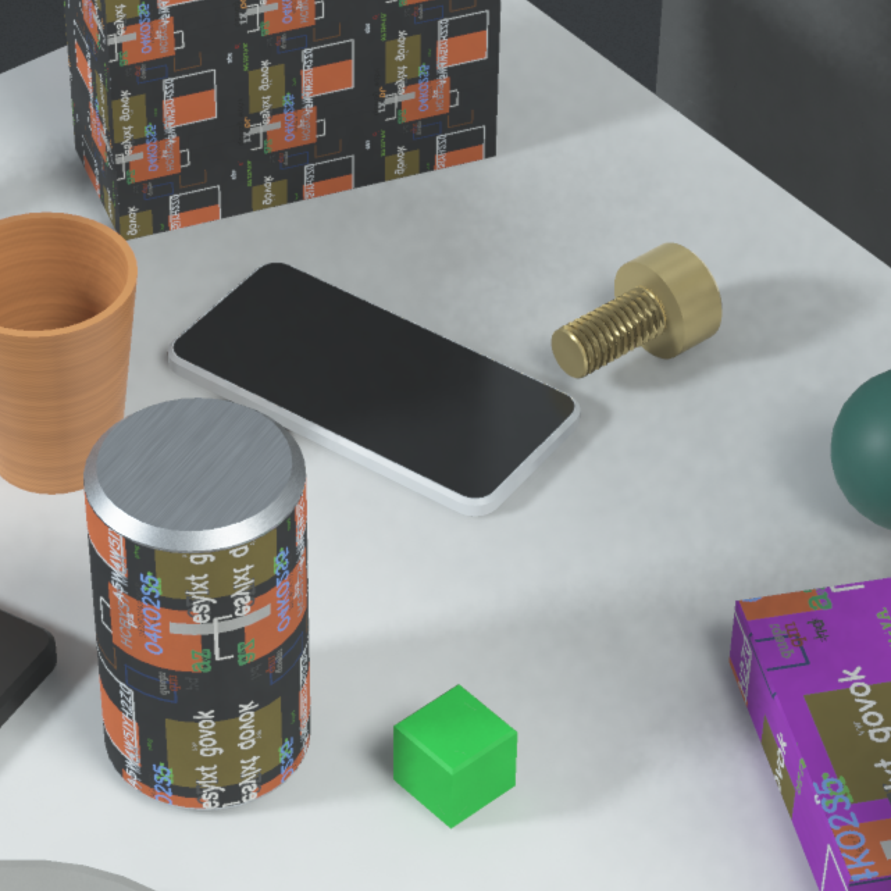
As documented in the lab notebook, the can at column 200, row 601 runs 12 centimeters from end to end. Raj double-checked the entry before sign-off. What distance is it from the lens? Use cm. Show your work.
Physical size ≈ 12.0 cm (as stated)
Edges: (193, 398), (201, 809)
Apparent size = sqrt((201 - 193)^2 + (809 - 398)^2) = 411 px
Focal length ≈ 3350 px
Distance from the camera = focal length * physical size / apparent size = 3350 * 12.0 / 411 = 97.8 cm
